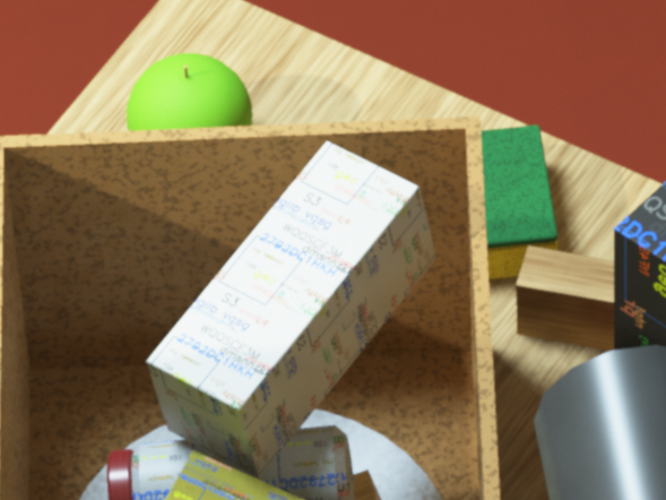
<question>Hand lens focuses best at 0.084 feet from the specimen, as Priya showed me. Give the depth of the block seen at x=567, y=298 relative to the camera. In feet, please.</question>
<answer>It's 12.5 feet away.</answer>
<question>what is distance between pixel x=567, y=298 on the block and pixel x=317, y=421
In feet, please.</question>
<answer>I get 0.6 feet.</answer>
